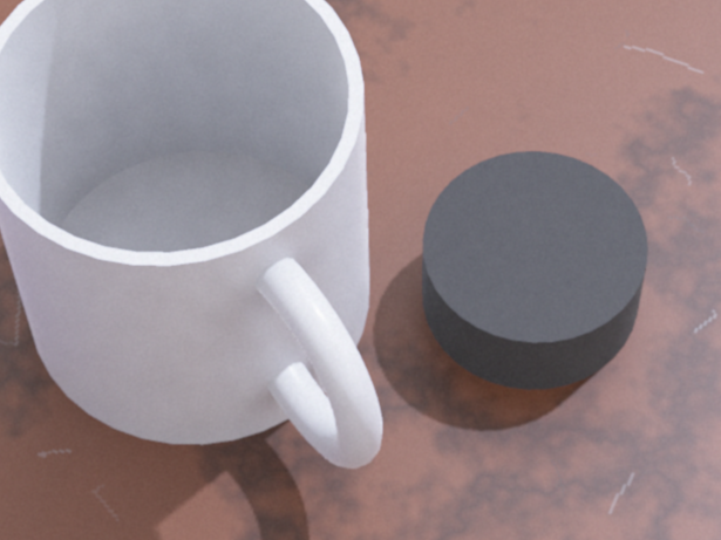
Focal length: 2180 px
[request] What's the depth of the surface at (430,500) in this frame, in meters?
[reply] 0.51 meters
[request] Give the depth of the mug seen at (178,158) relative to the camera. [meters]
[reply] 0.557 meters
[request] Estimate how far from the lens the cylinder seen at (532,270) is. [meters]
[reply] 0.515 meters
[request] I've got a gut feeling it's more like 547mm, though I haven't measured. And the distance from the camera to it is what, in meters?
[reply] 0.515 meters
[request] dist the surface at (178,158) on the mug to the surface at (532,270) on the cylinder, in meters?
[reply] 0.101 meters
